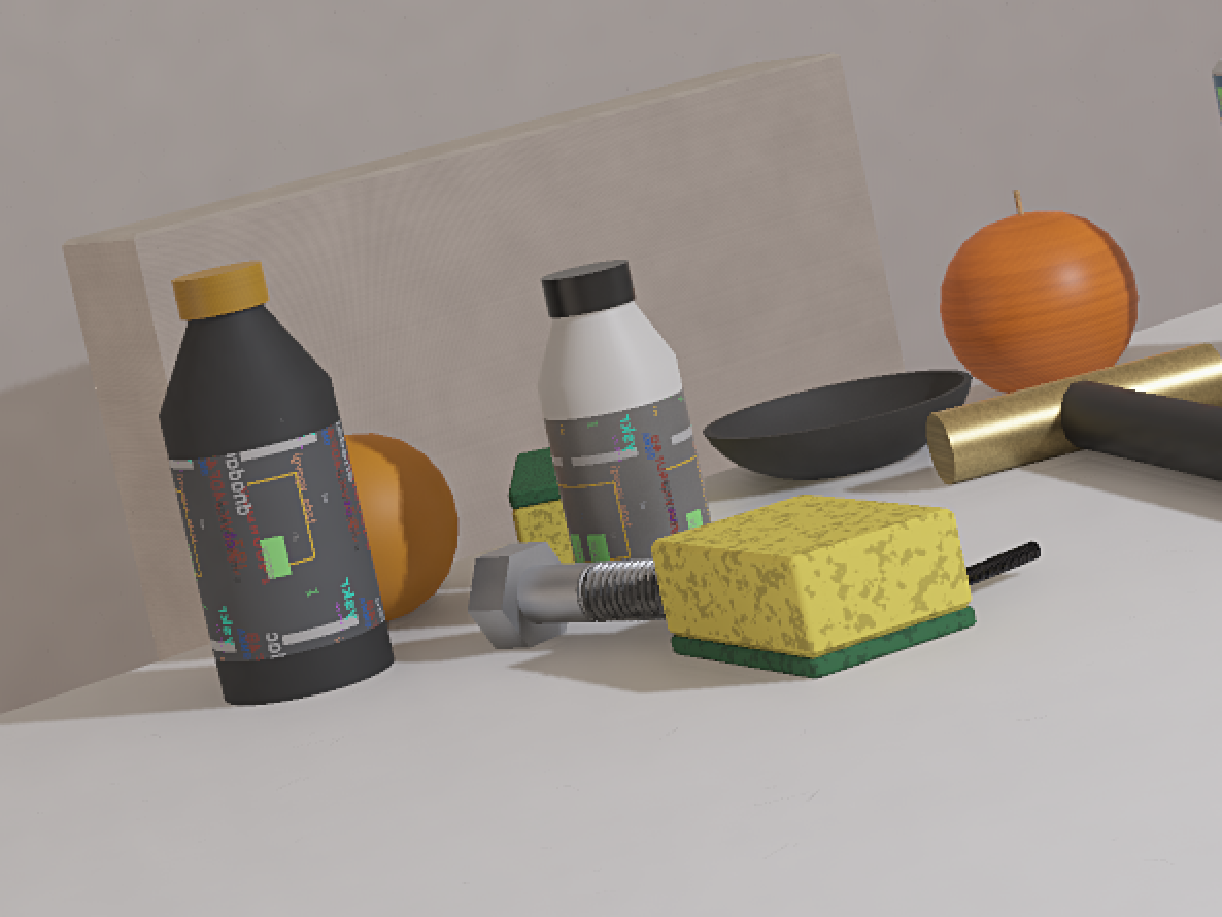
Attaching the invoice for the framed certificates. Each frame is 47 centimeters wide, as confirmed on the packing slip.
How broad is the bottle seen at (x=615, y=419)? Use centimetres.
4.6 centimeters

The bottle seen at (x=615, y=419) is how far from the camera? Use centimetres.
129.6 centimeters

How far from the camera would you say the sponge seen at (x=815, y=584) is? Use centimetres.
114.7 centimeters

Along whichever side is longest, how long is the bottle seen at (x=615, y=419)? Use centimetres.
9.9 centimeters

